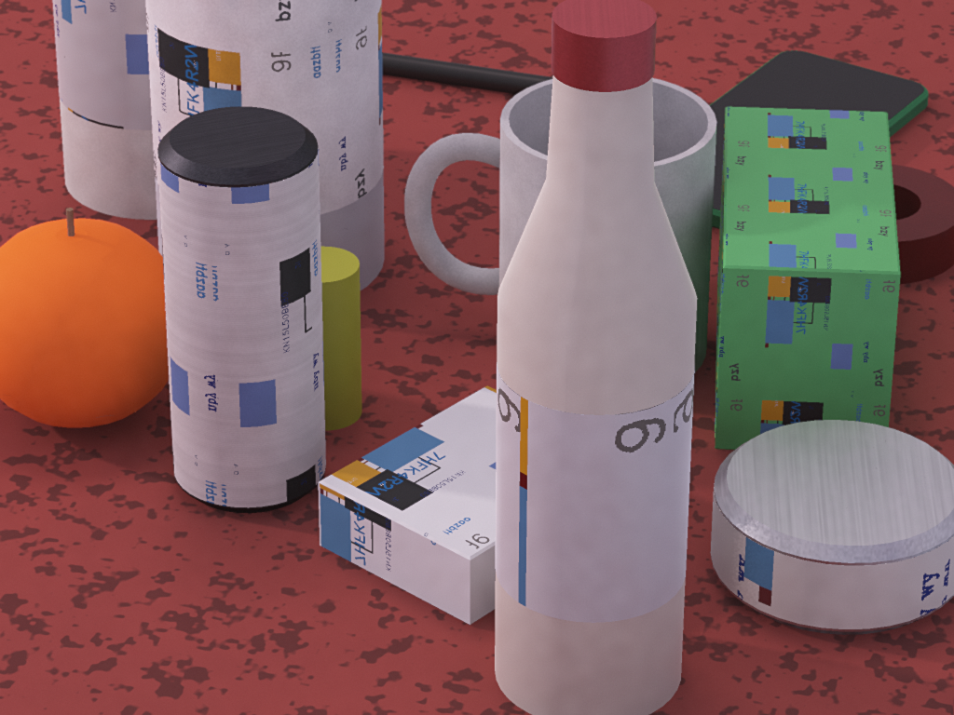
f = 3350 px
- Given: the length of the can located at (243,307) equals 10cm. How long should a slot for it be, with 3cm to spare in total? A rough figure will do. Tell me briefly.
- That comes to 13cm.
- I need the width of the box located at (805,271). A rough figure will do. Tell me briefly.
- 4cm
